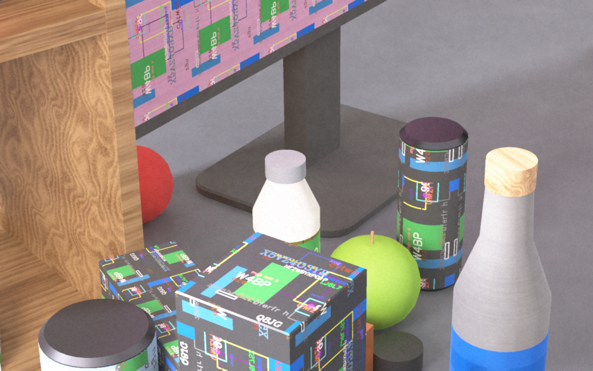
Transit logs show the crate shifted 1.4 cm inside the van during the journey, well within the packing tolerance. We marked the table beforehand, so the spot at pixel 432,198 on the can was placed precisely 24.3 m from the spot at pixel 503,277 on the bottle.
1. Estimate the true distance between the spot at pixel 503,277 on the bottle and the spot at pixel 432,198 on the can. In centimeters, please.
It looks closer to 24.3 cm, so I'd double-check that 24.3 m.
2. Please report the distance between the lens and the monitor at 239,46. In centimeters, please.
109.8 cm
